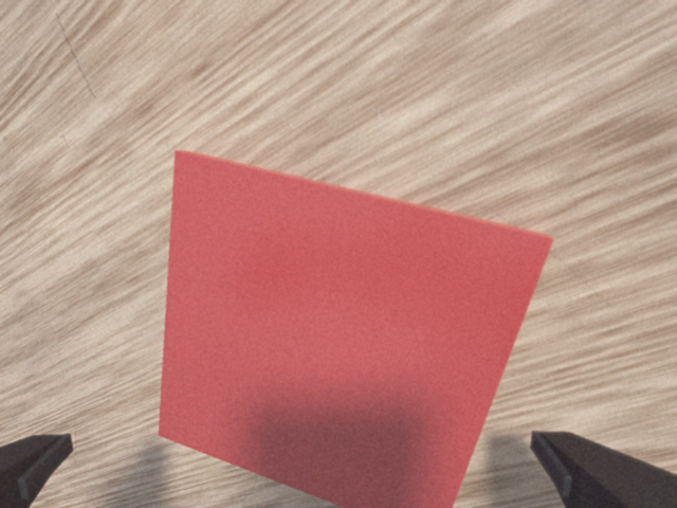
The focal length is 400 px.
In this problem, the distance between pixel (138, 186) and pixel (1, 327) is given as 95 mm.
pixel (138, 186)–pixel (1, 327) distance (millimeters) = 95
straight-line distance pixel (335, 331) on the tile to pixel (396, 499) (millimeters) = 60
